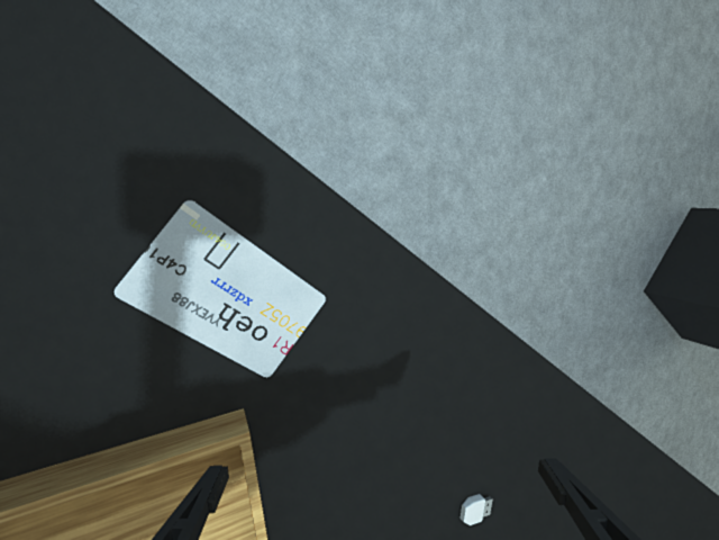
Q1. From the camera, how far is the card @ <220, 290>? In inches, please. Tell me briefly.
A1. The card @ <220, 290> is at a depth of 7.2 in.

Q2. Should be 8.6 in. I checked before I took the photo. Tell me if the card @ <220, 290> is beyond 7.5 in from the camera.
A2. Yes.

